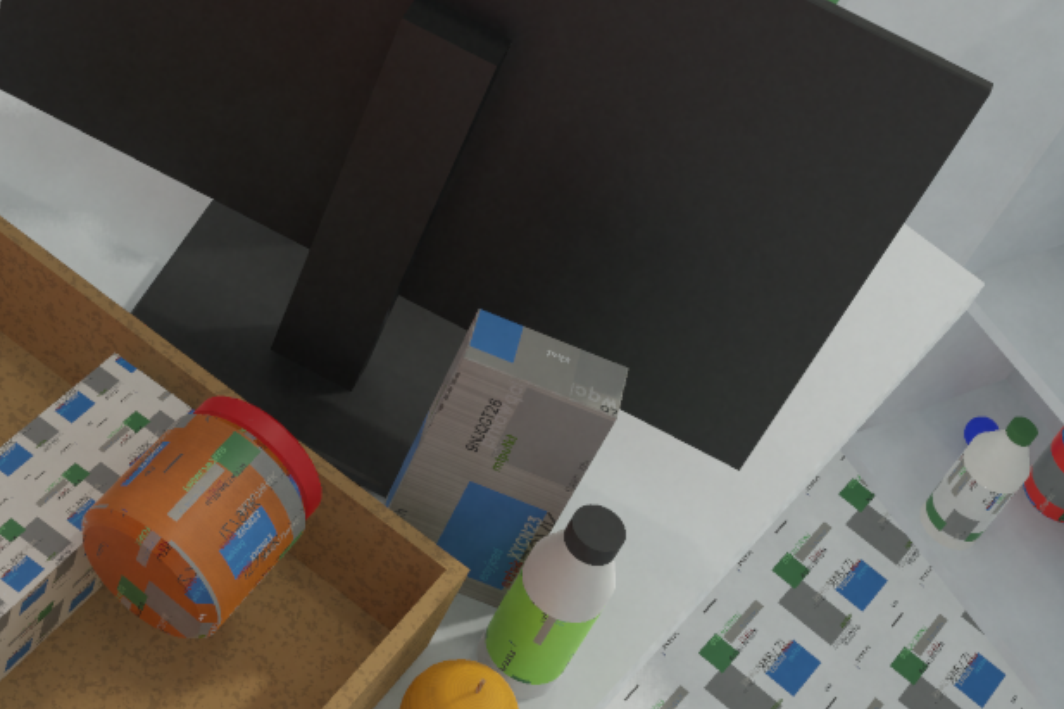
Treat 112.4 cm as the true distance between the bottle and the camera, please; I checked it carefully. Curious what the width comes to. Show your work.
Depth = 112.4 cm (given)
Opposite edges: (518, 575), (594, 622)
Apparent span = √((594 - 518)² + (622 - 575)²) = 89 px
Focal length ≈ 2210 px
Physical span = depth × apparent span / focal length = 112.4 × 89 / 2210 = 4.5 cm
